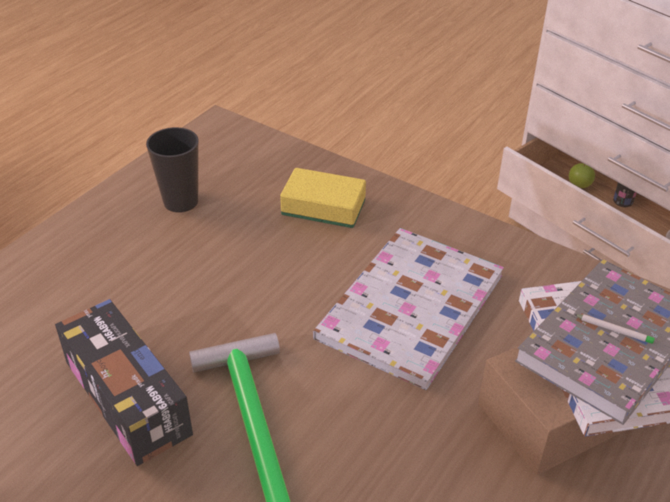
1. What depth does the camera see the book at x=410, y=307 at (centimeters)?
114.6 cm
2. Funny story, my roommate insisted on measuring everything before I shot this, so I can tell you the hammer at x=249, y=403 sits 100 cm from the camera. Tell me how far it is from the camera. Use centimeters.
100 cm
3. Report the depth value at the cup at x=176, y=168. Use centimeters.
123.2 cm
